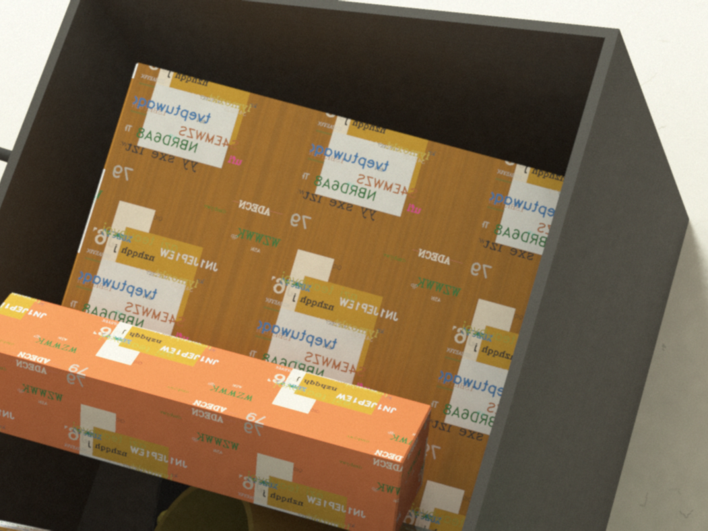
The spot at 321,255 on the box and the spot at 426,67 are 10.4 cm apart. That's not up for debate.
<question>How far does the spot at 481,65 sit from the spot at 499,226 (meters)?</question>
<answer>0.079 m</answer>
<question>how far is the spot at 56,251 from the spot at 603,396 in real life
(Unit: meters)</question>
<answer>0.235 m</answer>
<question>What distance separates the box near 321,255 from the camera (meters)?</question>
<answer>0.998 m</answer>
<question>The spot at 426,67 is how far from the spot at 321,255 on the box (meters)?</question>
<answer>0.104 m</answer>
